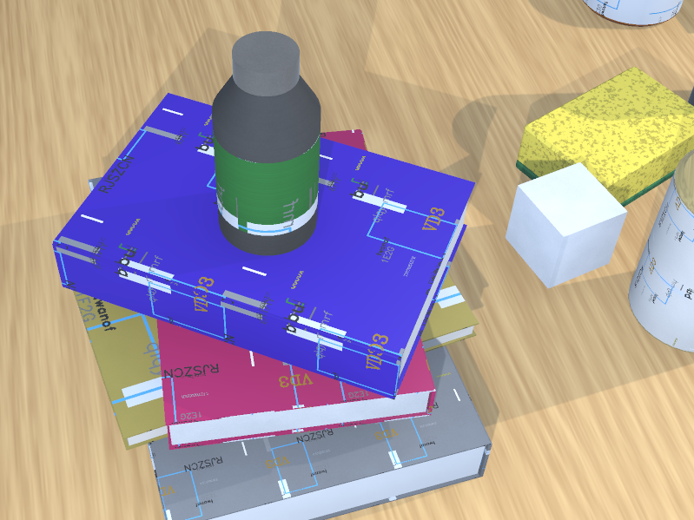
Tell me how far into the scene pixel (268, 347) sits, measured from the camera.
20.6 in
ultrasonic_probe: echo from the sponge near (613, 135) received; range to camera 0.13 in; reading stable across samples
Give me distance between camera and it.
About 27.6 in, going by the photo. Is 0.13 in a typo?
